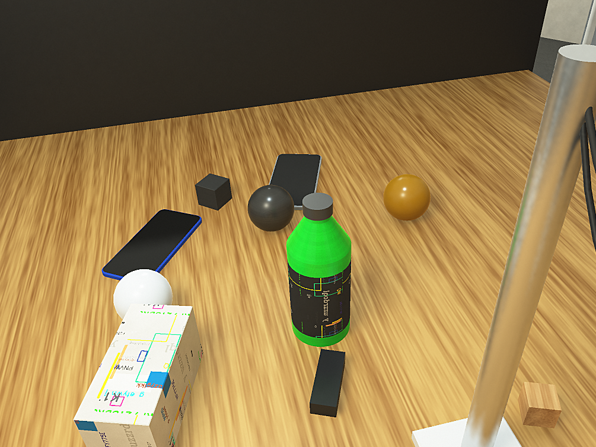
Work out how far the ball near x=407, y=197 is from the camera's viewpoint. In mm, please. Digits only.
738
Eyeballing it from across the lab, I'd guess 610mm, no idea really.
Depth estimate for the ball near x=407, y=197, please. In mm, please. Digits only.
738
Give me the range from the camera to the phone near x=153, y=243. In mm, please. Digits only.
751
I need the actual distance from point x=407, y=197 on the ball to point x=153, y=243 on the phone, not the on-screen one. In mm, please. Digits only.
358
